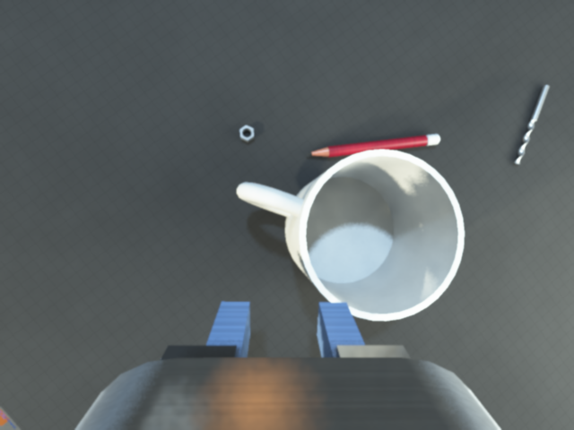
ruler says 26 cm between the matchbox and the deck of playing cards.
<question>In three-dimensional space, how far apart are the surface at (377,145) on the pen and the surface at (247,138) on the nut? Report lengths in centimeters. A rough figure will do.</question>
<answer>Straight line: 10 cm.</answer>
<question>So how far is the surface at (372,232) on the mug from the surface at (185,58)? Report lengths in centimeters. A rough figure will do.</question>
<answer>I'd say 19 cm.</answer>
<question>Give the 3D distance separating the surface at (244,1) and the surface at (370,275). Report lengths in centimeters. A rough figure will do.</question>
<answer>~23 cm</answer>
